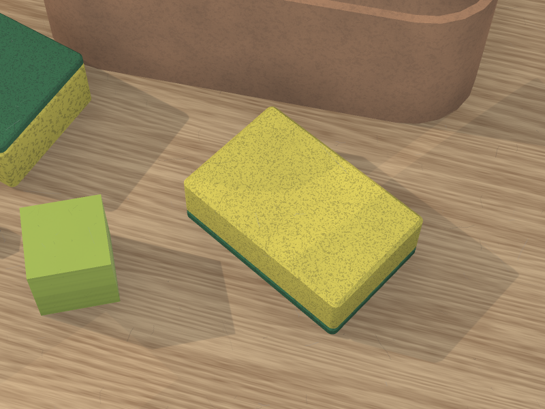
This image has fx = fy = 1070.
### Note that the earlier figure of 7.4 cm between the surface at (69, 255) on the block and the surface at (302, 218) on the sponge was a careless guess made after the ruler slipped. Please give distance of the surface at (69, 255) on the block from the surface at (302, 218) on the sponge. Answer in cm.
Roughly 11.6 cm in a straight line.

